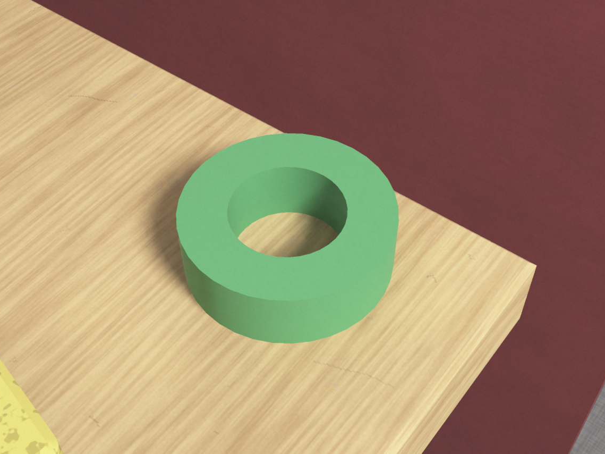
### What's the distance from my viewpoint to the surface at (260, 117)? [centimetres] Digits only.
78.7

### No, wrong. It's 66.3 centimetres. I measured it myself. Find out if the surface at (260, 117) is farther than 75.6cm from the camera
No

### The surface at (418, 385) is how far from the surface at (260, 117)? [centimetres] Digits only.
49.7

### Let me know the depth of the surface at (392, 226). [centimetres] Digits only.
19.1

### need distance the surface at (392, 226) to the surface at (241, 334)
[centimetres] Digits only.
4.1

